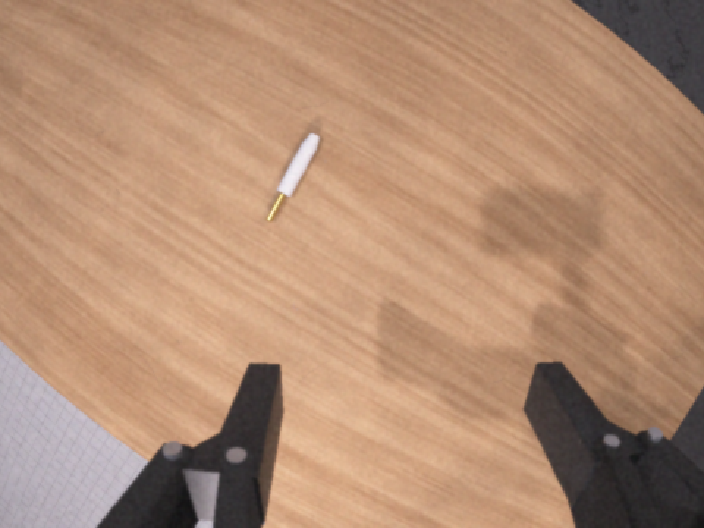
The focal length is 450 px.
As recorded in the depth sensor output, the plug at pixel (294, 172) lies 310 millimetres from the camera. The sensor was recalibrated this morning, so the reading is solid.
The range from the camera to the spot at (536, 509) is 340 millimetres.
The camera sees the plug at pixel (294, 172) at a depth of 310 millimetres.
